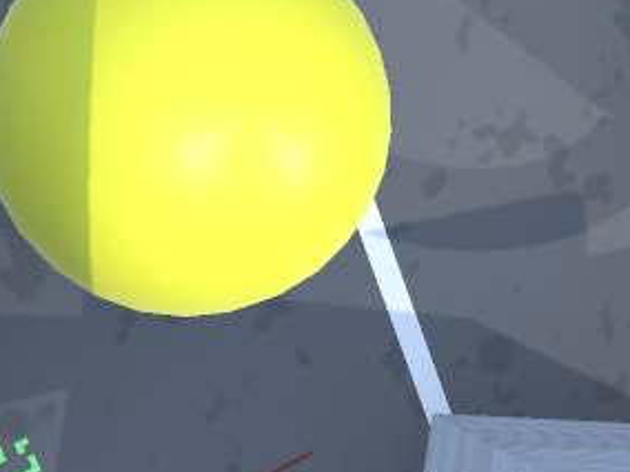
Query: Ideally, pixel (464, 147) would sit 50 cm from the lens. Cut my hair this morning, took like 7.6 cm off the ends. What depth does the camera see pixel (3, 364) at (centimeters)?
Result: The depth of pixel (3, 364) is 11.5 cm.
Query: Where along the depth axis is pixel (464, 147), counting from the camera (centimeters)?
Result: The depth of pixel (464, 147) is 13.2 cm.
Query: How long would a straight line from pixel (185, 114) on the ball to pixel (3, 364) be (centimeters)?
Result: Measured point to point, pixel (185, 114) on the ball and pixel (3, 364) are 4.9 cm apart.
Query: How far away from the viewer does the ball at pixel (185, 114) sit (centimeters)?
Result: The camera sees the ball at pixel (185, 114) at a depth of 8 cm.
